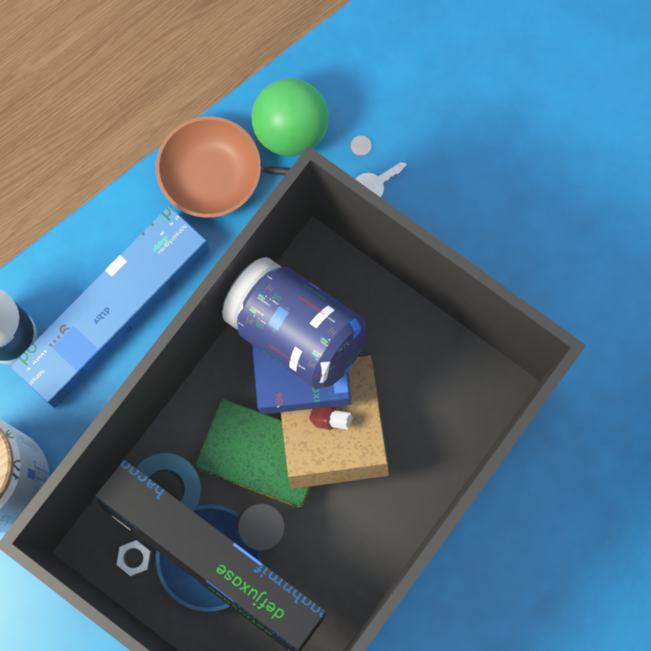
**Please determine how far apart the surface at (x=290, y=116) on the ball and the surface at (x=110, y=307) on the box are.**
Around 220 millimeters.

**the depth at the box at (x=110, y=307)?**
Around 1269 millimeters.

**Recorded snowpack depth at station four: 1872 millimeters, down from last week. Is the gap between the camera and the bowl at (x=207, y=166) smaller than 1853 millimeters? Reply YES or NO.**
YES.

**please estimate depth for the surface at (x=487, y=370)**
Around 1293 millimeters.

